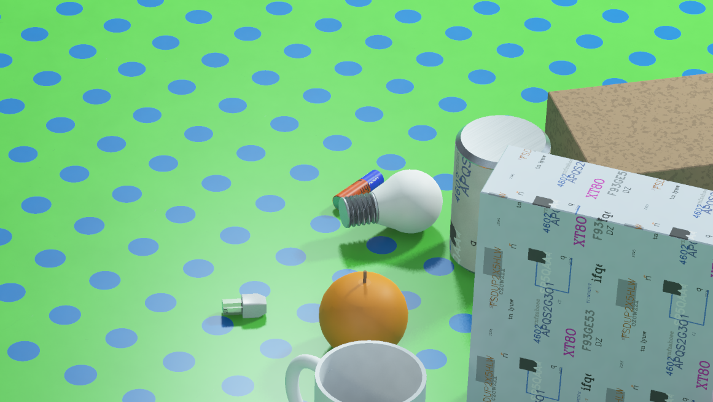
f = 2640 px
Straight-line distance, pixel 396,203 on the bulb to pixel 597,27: 39 cm.
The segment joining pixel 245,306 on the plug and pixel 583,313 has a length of 30 cm.
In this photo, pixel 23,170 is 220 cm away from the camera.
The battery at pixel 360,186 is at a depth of 217 cm.
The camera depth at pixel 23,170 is 220 cm.
